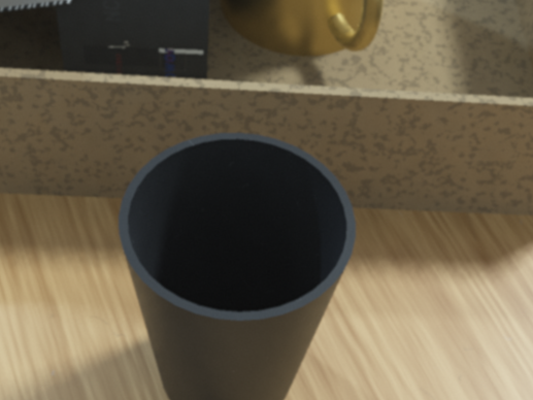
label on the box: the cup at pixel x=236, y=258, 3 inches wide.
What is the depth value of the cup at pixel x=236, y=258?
15.2 inches

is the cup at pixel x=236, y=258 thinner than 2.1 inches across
No

